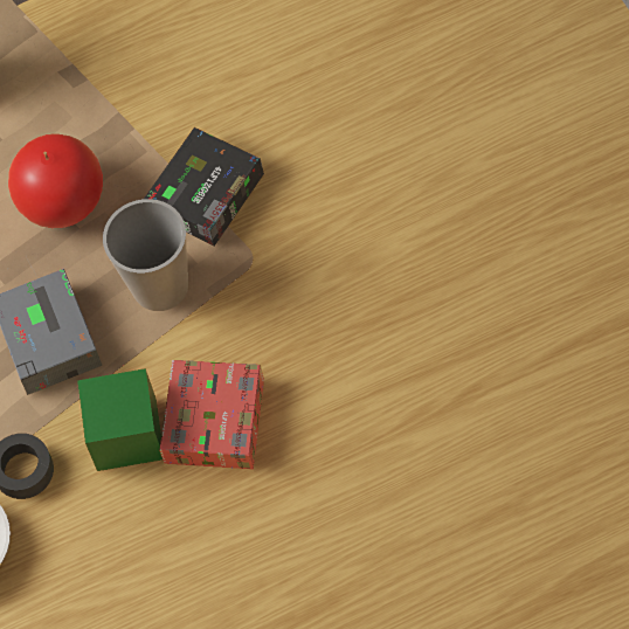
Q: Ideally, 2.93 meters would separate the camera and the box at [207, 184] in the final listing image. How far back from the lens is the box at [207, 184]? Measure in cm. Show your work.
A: Physical size ≈ 7.6 cm
Opposite edges: (170, 159), (240, 207)
Size in the image = √((240 − 170)² + (207 − 159)²) = 85 px
Focal length ≈ 2500 px
Depth = focal length × physical size ÷ size in the image = 2500 × 7.6 ÷ 85 = 223.5 cm
